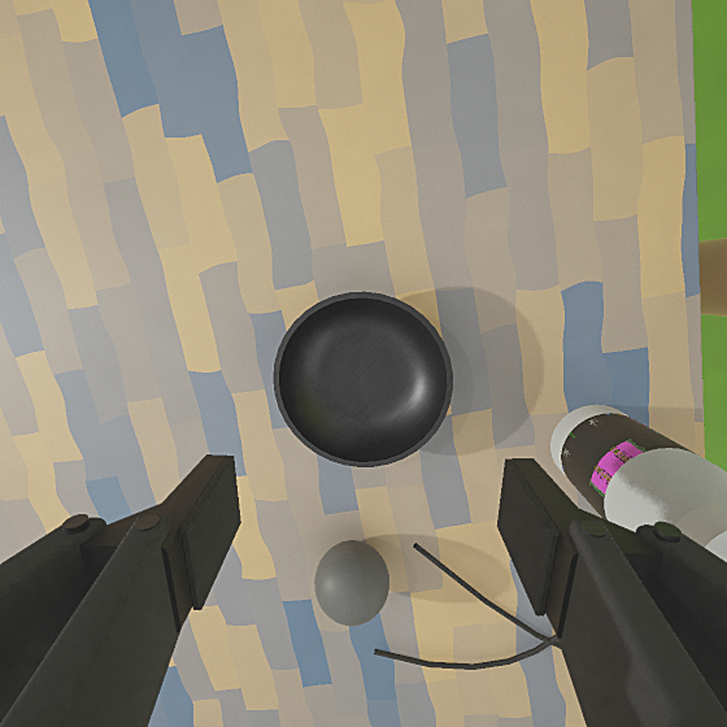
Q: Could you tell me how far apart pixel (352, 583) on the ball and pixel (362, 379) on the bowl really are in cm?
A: ~10.7 centimetres.
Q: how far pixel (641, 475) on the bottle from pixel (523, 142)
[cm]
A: ~16.1 centimetres.
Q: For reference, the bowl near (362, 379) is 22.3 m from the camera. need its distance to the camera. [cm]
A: About 22.3 centimetres, going by the photo. Is 22.3 m a typo?
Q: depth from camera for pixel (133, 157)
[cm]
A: ~21.4 centimetres.
